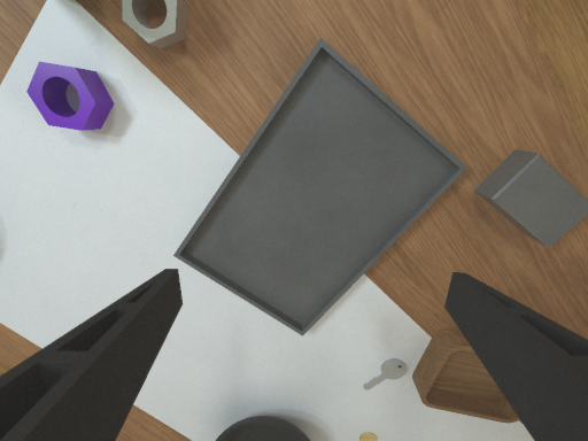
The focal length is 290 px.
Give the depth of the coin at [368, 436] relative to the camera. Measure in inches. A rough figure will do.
13
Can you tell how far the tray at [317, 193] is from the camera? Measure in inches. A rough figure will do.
9
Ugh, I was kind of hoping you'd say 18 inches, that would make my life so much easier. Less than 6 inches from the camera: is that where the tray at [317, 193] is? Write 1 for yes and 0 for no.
0
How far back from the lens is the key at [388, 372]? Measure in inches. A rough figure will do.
11
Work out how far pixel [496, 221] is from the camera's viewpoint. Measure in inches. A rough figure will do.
9
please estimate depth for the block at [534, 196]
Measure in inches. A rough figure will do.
8
